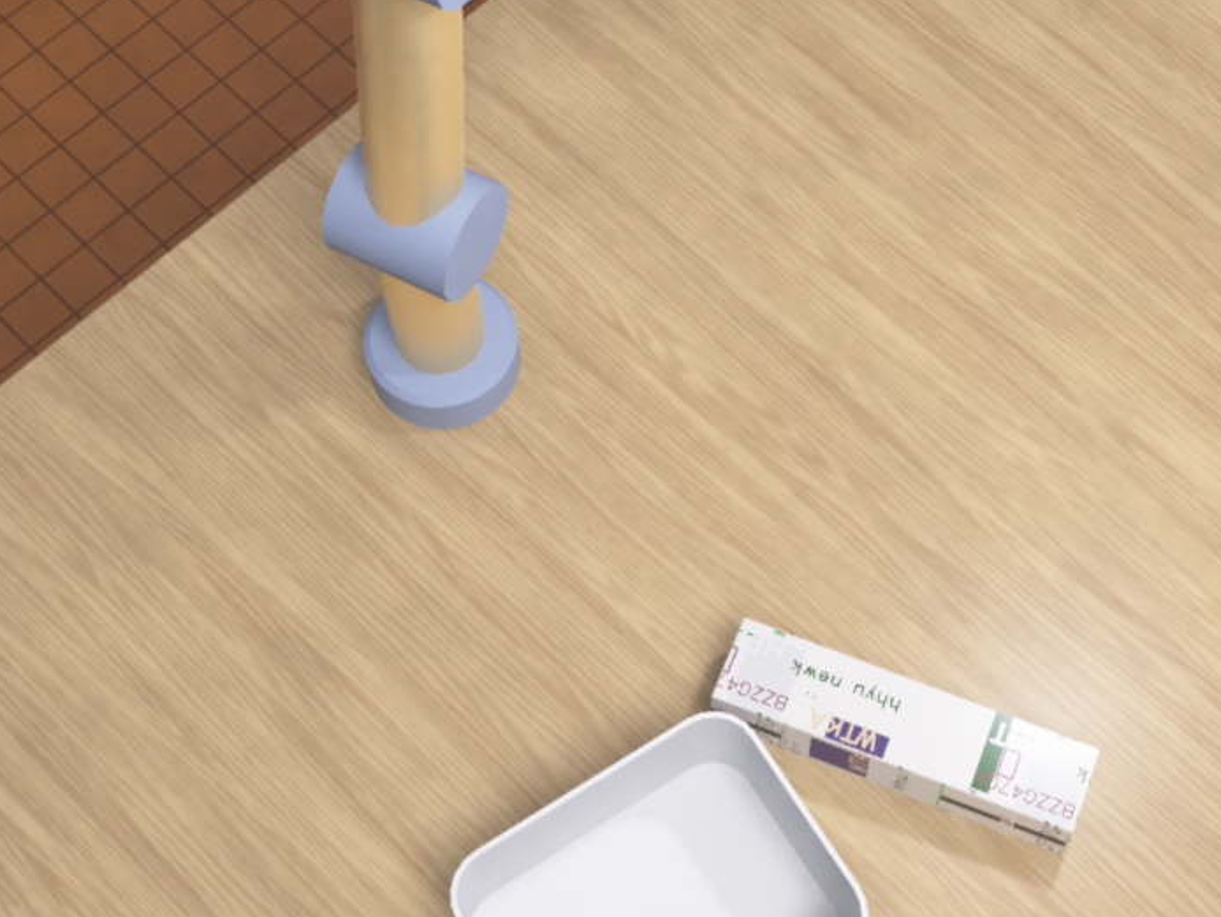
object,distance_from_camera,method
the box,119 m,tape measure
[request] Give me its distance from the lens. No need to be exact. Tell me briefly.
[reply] Roughly 119 cm. The 119 m figure must have the wrong number or unit.
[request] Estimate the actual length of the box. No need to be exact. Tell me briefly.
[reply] Approximately 19 cm.
